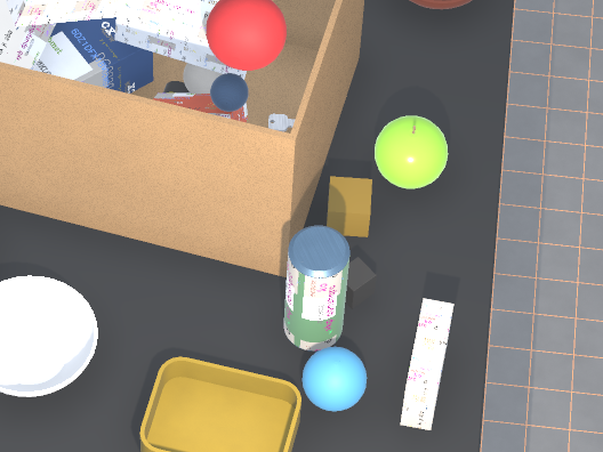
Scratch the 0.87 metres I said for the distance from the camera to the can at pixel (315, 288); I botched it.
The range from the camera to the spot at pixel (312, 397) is 2.22 metres.
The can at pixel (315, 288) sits 2.18 metres from the camera.
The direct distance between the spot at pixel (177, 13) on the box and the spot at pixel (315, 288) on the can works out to 0.29 metres.
